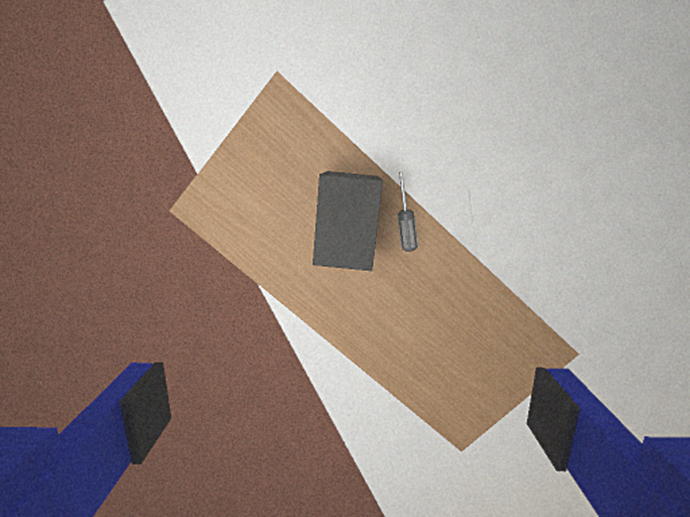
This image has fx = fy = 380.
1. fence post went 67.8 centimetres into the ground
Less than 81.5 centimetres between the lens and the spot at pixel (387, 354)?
Yes.
